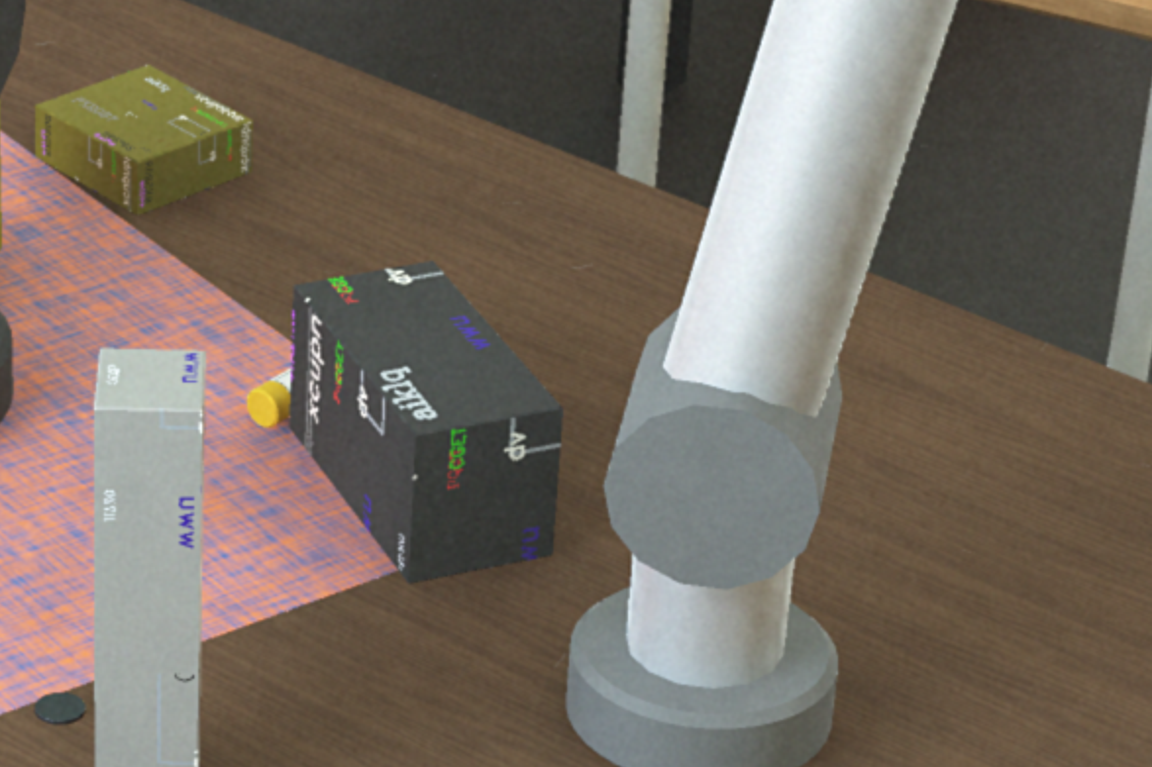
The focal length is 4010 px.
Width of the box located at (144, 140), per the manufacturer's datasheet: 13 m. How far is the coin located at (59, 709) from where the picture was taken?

1.59 m

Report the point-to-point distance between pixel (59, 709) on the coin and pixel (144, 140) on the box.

0.44 m

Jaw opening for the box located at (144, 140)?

About 0.09 m, going by the photo. Is 13 m a typo?

